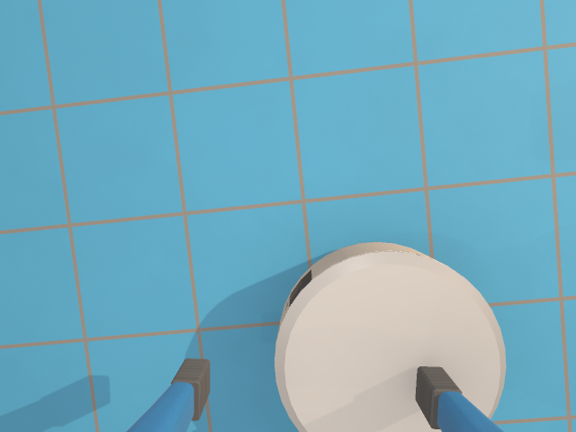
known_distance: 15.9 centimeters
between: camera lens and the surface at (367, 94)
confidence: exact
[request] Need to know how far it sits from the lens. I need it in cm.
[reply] 15.9 centimeters
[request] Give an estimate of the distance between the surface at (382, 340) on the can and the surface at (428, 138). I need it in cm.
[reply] 8.5 centimeters
